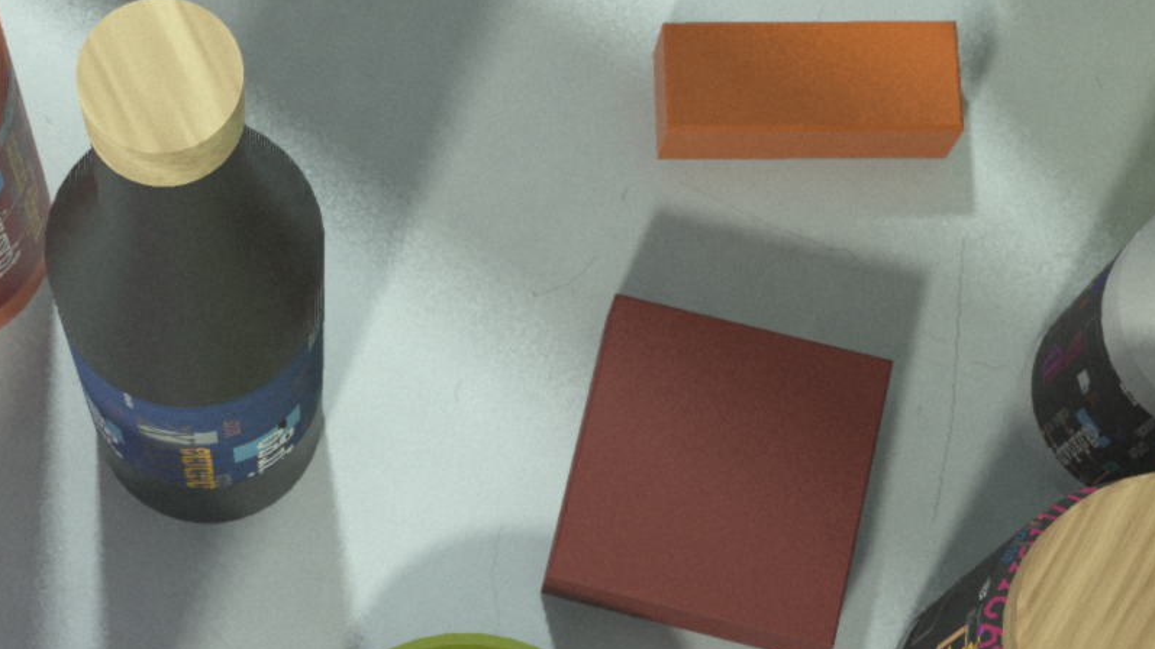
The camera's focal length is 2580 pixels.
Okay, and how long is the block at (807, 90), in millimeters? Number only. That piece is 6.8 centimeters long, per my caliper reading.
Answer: 68
